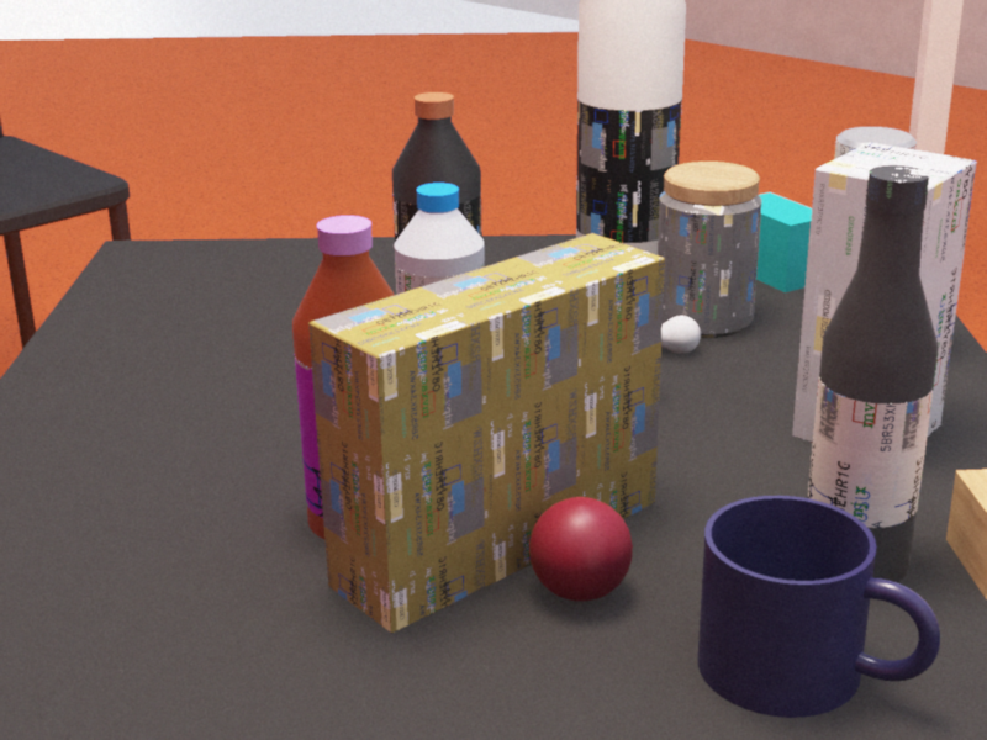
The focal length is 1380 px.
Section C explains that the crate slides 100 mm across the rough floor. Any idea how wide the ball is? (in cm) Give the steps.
Distance from the camera ≈ 74.6 cm
Endpoints: (544, 512), (617, 586)
Apparent size = √((617 − 544)² + (586 − 512)²) = 104 px
Actual size = distance from the camera × apparent size ÷ focal length = 74.6 × 104 ÷ 1380 = 5.6 cm
